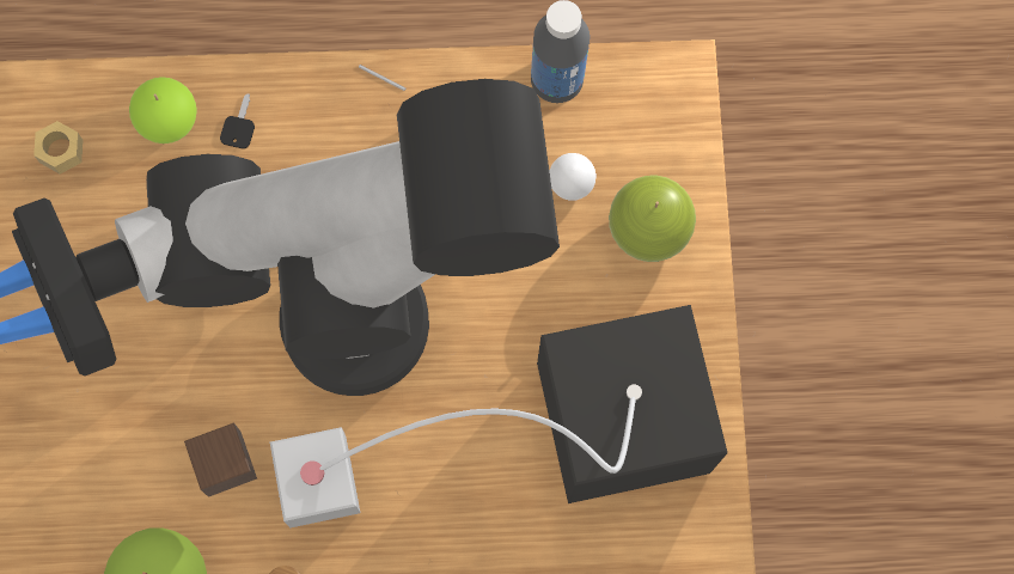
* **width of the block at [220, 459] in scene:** 0.05 m
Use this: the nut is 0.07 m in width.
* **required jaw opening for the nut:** 0.07 m
